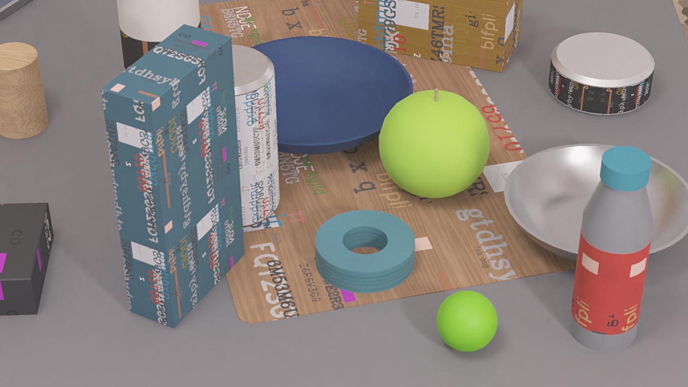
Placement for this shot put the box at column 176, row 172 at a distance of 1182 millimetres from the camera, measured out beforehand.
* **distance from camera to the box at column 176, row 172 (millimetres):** 1182
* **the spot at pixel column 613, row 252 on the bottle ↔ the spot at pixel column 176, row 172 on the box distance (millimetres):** 378
